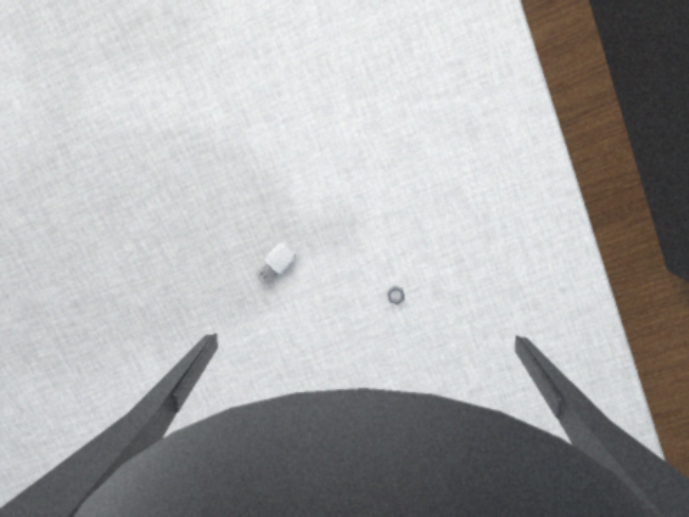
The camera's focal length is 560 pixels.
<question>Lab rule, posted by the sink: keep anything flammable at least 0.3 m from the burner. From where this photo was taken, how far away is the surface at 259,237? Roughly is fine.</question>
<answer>Approx. 0.44 m</answer>
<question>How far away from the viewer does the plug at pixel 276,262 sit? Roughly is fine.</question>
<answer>Approx. 0.43 m</answer>
